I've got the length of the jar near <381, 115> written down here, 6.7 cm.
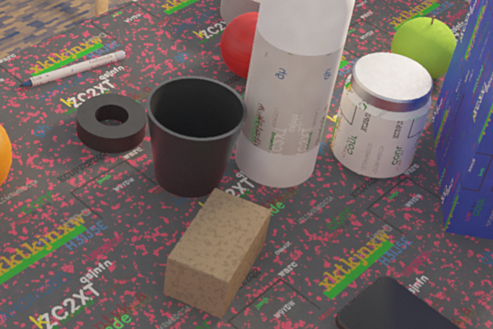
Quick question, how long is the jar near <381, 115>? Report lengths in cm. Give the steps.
Actual size = 6.7 cm (as stated)
No estimate is needed, so the answer is 6.7 cm.
